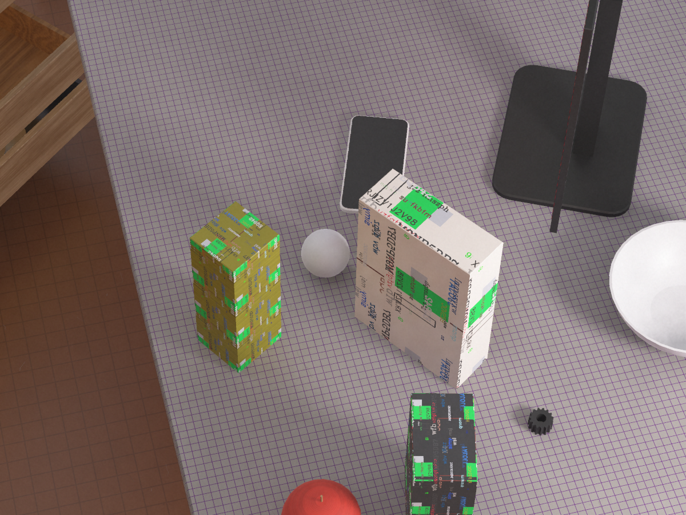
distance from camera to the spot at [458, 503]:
6.3 ft.
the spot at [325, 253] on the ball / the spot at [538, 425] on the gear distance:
1 ft.
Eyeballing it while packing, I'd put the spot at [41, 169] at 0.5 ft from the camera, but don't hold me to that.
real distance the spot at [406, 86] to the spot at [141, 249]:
1.4 ft.
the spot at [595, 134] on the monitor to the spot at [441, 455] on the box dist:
1.8 ft.
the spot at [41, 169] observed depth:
10.1 ft.
